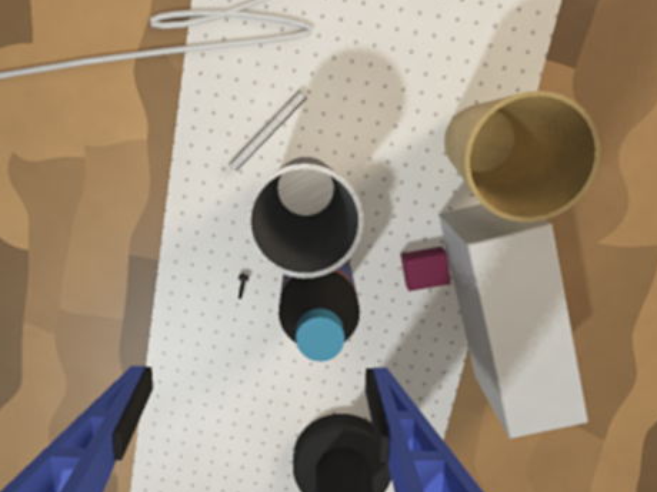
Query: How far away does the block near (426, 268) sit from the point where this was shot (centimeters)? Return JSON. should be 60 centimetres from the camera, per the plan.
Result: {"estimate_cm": 45.1}
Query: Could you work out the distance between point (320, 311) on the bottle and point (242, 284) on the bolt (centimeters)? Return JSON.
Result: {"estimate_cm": 13.5}
